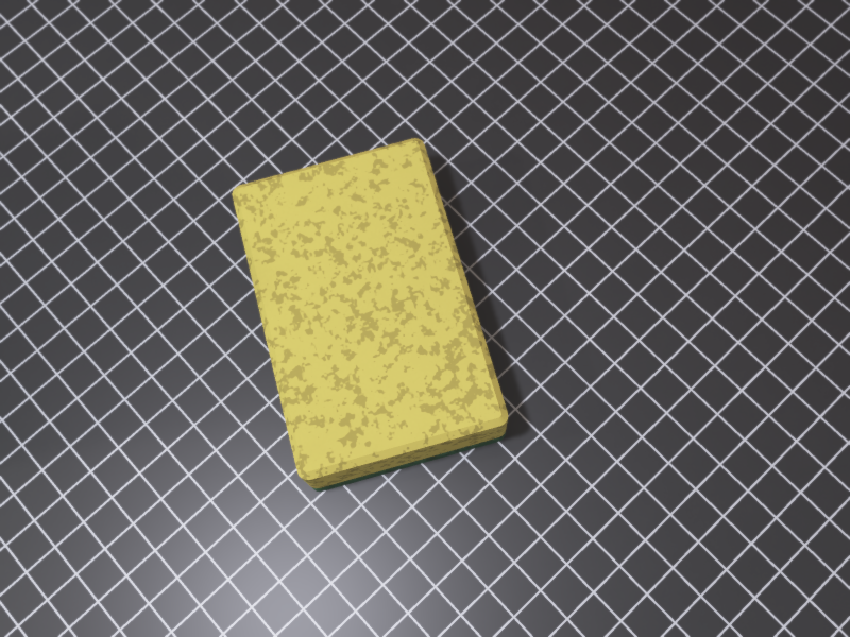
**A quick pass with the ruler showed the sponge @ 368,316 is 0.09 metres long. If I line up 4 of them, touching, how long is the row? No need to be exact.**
0.36 metres

